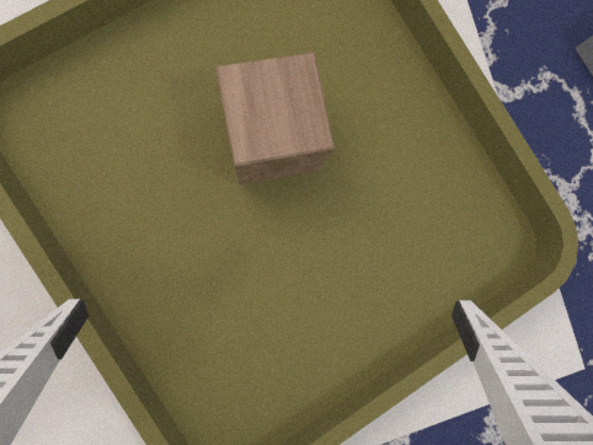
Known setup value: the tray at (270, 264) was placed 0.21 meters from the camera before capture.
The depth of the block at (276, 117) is 0.17 meters.
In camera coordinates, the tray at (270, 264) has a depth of 0.21 meters.
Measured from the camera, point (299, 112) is 0.18 meters away.
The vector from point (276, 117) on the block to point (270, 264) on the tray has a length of 0.07 meters.
